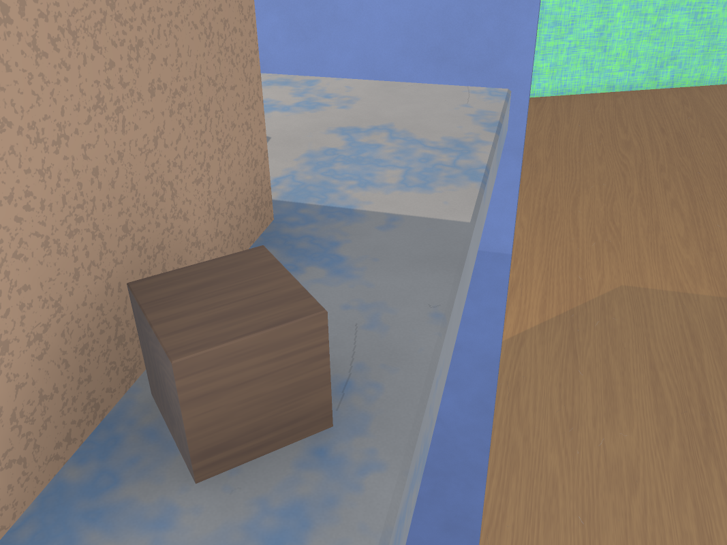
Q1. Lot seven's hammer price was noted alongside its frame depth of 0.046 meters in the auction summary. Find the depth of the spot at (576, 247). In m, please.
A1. 1.723 meters

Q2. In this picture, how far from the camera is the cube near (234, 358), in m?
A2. 0.158 meters

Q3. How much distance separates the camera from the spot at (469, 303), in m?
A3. 0.601 meters

